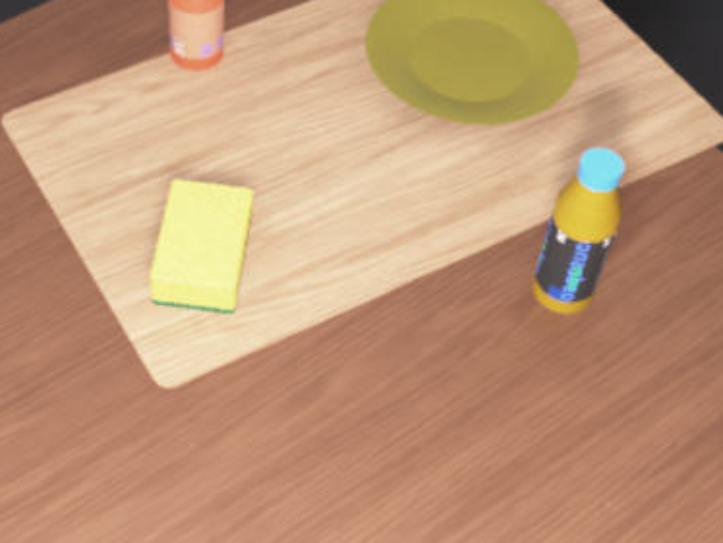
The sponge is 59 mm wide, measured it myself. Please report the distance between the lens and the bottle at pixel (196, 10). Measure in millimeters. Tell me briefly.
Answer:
Depth: 1052 millimeters.
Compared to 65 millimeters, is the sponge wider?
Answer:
no
